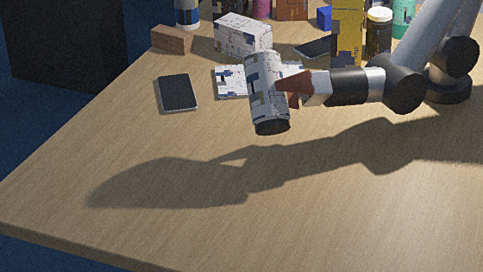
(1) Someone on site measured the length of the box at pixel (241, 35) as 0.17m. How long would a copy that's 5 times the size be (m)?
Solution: 0.85
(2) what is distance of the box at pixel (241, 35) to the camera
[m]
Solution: 2.15
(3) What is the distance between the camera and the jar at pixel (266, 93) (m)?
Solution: 1.71
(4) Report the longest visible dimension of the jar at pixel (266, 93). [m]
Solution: 0.18
